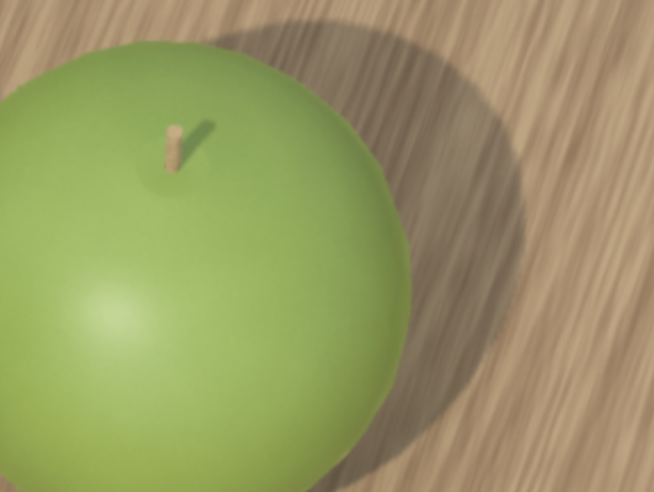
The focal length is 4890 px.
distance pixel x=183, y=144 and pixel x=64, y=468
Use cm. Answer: 5.4
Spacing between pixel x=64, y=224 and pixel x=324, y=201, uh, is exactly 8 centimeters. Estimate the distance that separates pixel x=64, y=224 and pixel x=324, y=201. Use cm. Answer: 8
